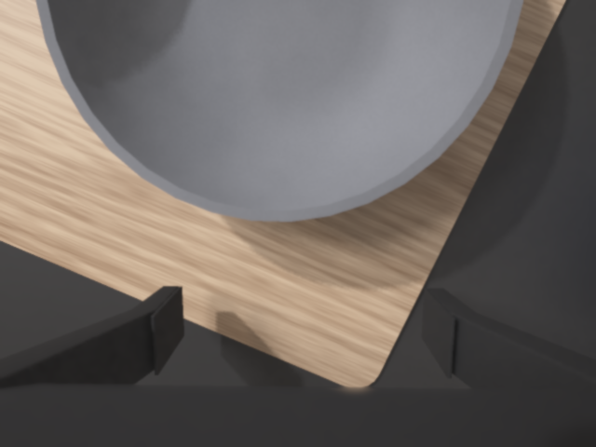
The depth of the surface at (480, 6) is 10.5 cm.
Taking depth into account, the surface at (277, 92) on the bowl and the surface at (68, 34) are 5.9 cm apart.
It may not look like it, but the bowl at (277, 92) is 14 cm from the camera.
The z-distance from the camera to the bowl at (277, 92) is 14 cm.
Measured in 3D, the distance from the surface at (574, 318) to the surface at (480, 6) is 11.7 cm.
